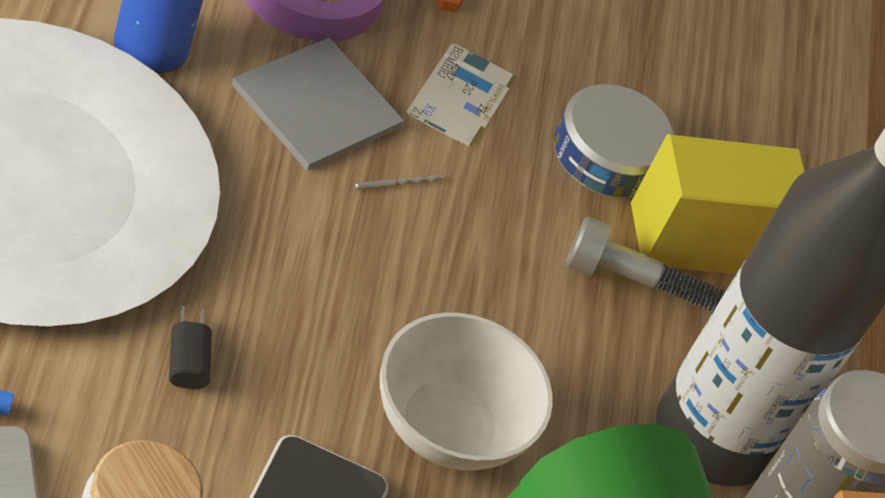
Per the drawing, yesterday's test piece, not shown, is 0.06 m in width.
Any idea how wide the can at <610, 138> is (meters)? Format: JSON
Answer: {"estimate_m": 0.07}
